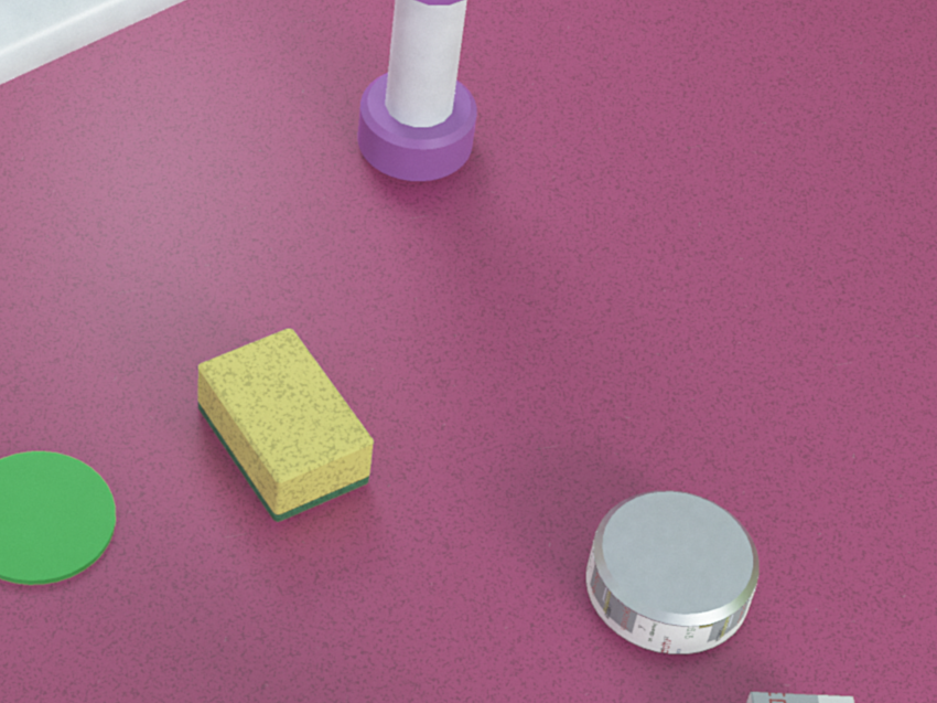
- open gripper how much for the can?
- 0.083 m.
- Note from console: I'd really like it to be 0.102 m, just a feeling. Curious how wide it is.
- 0.083 m.
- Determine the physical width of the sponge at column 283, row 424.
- 0.068 m.
